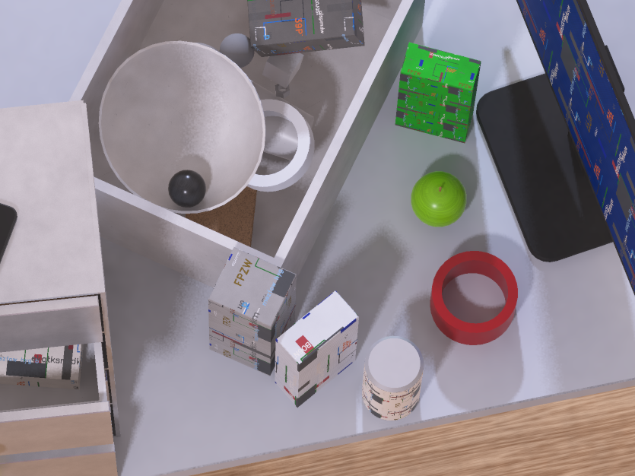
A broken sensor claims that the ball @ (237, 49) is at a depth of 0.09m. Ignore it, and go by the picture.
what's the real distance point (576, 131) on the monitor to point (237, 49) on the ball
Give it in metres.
Looks like 0.4m.
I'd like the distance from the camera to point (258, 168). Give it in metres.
It's 4.72m away.
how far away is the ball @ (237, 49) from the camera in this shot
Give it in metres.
That's 4.6m.
